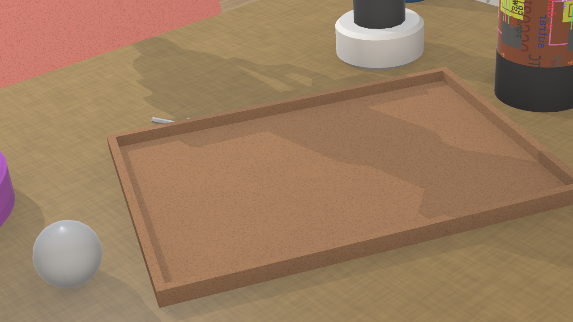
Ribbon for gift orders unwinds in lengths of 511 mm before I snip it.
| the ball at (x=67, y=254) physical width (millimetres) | 42 |
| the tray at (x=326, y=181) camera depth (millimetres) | 655 |
